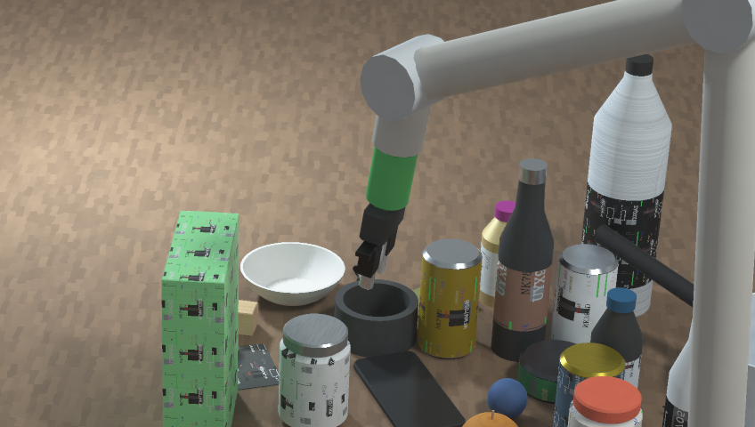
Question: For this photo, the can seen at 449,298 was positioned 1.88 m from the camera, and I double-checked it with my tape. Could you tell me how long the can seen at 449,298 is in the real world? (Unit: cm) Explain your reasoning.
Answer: Depth = 188.0 cm (given)
Edge pixels: (446, 359), (453, 239)
Apparent size = √((453 - 446)² + (359 - 239)²) = 120 px
Focal length ≈ 1930 px
Actual size = depth × apparent size / focal length = 188.0 × 120 / 1930 = 11.7 cm
